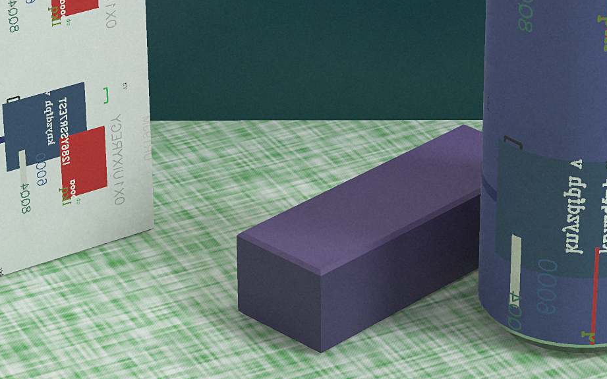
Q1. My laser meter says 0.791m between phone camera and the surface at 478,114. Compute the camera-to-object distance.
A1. 0.791m

